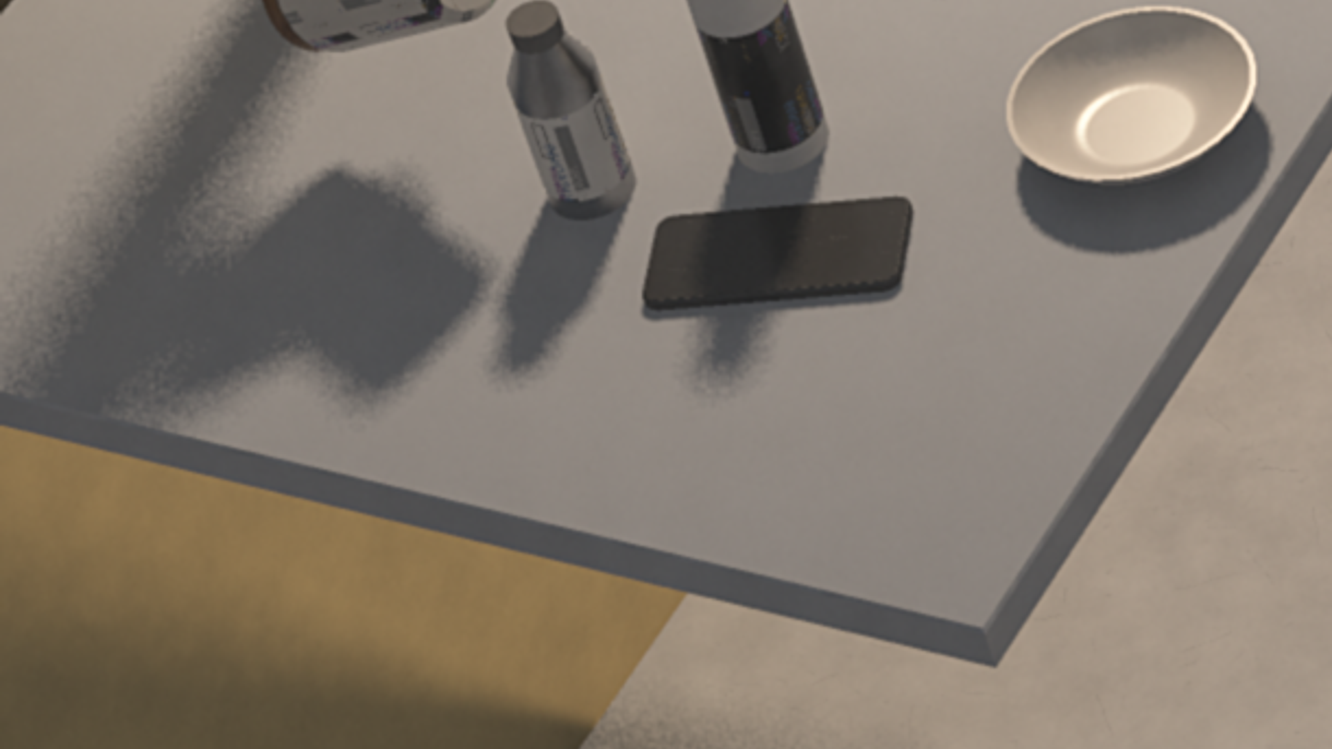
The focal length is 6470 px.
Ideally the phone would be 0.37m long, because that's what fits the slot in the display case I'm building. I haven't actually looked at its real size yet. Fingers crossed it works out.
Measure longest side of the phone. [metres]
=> about 0.15m
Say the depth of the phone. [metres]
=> about 3.54m
